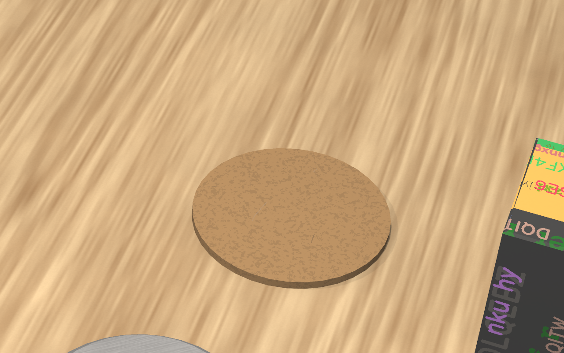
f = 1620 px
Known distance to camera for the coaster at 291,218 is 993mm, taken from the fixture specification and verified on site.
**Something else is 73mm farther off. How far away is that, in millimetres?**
1066mm

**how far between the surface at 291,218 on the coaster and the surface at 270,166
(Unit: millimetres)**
50mm

